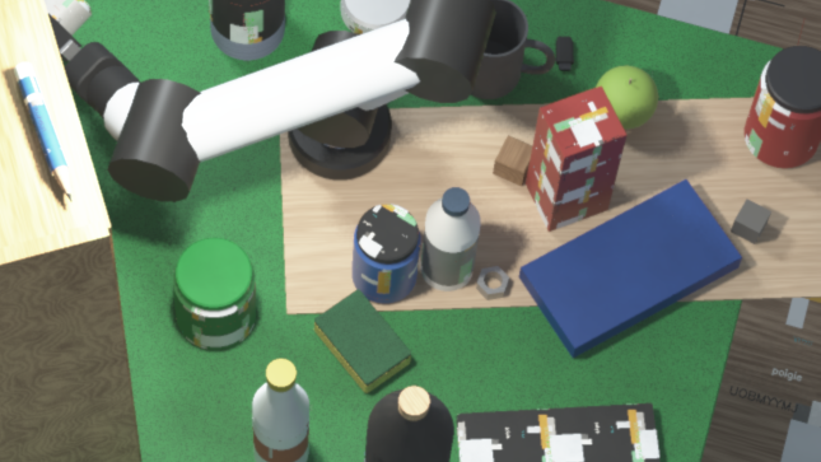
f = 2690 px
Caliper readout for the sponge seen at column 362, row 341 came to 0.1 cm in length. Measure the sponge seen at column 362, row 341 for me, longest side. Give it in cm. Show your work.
0.1 cm can't be right, so I'll go by the picture.
Distance ~ 296.8 cm
Edges: (334, 306), (391, 376)
Size in pixels = sqrt((391 - 334)**2 + (376 - 306)**2) = 90 px
Physical size = distance * size in pixels / focal length = 296.8 * 90 / 2690 = 9.9 cm
